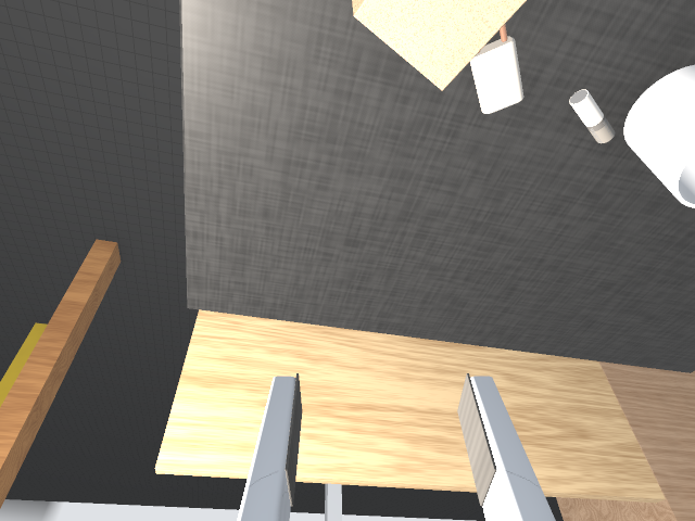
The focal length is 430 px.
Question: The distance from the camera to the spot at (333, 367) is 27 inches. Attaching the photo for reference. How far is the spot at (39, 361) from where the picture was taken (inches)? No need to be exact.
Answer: 46

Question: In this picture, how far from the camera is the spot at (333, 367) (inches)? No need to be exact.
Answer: 27

